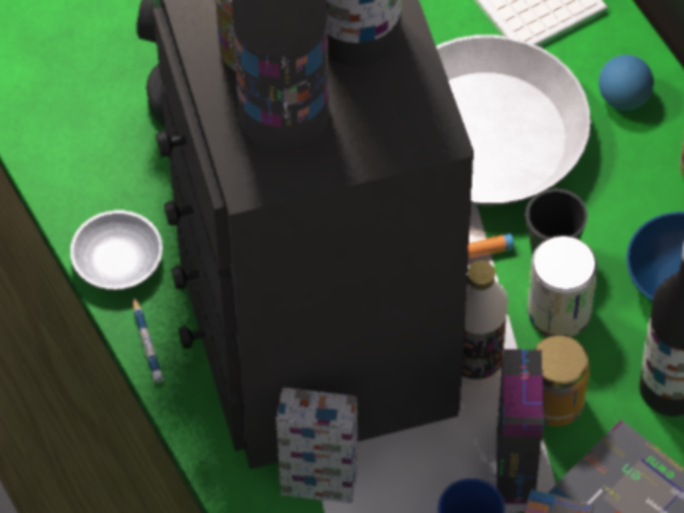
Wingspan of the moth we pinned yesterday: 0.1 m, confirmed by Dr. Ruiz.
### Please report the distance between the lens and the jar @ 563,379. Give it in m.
3.13 m

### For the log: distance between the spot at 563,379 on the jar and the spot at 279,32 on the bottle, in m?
0.69 m

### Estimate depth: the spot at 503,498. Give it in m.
3.15 m

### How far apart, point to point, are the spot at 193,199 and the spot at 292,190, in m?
0.22 m

